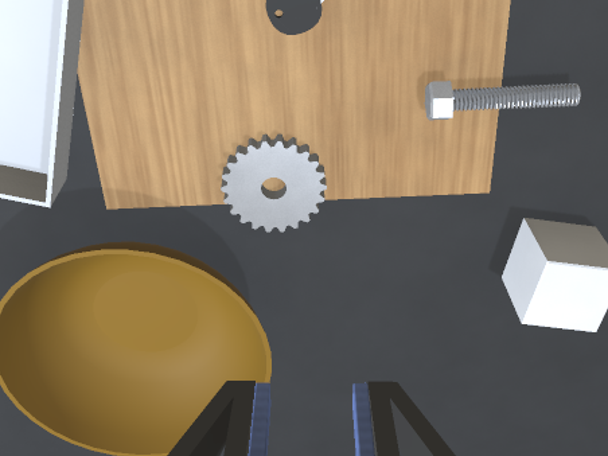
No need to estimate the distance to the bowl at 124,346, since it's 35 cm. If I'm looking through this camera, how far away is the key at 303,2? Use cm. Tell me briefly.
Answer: That's 26 cm.
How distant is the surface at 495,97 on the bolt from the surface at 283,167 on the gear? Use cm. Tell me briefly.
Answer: It comes to 9 cm.
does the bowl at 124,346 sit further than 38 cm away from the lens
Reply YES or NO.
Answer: NO
